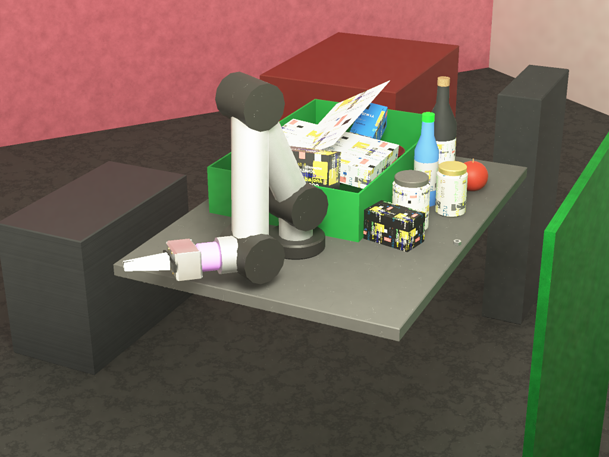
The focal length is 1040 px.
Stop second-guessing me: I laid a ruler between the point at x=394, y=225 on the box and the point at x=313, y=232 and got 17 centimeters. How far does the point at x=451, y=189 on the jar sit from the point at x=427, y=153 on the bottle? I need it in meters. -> Roughly 0.1 m.
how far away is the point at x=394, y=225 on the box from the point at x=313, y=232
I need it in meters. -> 0.17 m.
